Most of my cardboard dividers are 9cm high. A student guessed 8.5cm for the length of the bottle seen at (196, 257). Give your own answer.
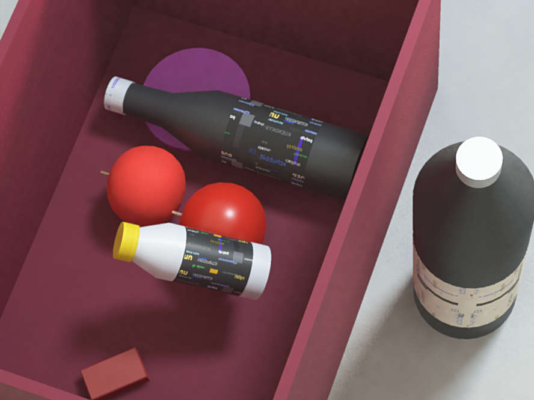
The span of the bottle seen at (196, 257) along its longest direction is 12.5cm.
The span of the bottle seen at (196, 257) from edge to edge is 4.5cm.
